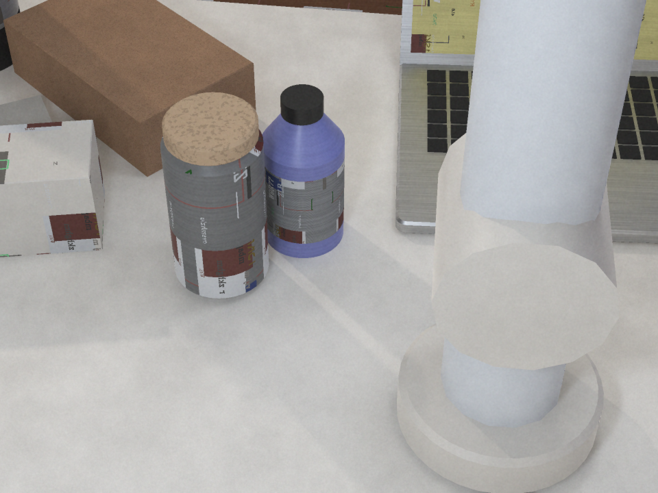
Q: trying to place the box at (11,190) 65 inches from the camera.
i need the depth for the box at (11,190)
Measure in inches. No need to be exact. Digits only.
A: 33
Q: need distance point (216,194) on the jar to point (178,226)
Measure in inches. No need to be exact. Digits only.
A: 2
